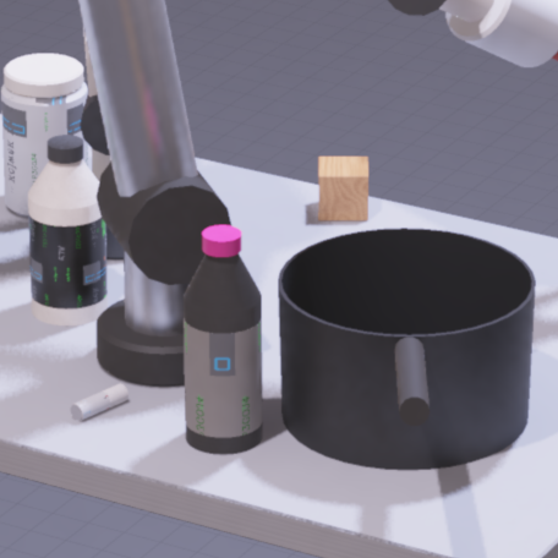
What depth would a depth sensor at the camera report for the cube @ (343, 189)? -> approx. 3.68 m
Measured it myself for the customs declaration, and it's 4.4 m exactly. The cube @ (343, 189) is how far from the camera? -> 4.4 m
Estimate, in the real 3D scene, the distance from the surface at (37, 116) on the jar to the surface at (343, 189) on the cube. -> approx. 0.32 m
